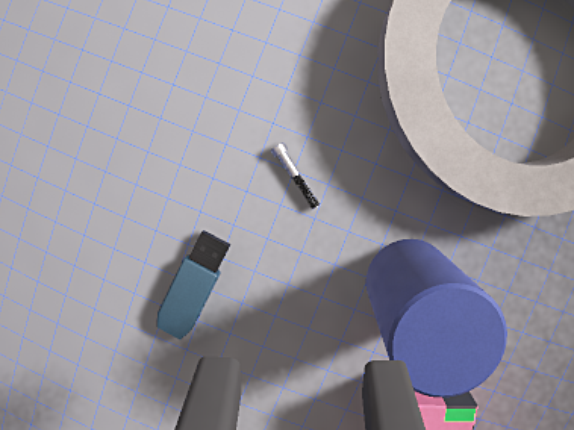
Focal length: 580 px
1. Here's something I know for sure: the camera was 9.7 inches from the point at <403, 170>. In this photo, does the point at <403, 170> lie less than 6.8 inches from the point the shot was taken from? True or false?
false
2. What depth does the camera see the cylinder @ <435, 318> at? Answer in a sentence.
The z-distance from the camera to the cylinder @ <435, 318> is 6.6 inches.
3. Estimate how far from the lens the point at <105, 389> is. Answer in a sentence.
The distance from the camera to the point at <105, 389> is 10.5 inches.
